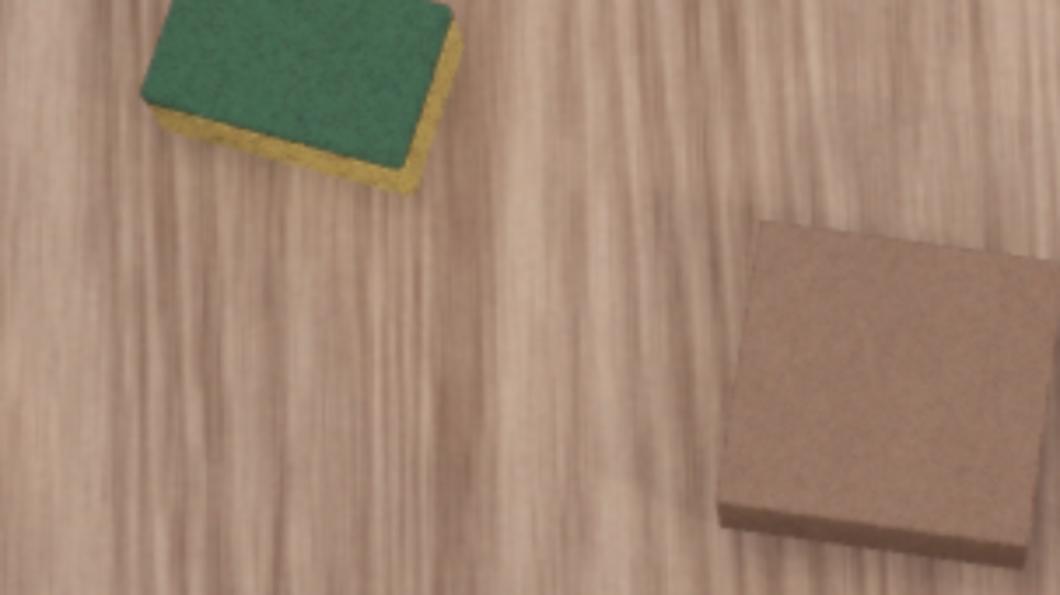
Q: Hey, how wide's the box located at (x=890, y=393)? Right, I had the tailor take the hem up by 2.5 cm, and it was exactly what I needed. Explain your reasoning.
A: Depth ≈ 106.3 cm
Edges: (736, 372), (1045, 416)
Size in the image = √((1045 − 736)² + (416 − 372)²) = 312 px
Focal length ≈ 3390 px
Real size = depth × size in the image ÷ focal length = 106.3 × 312 ÷ 3390 = 9.8 cm
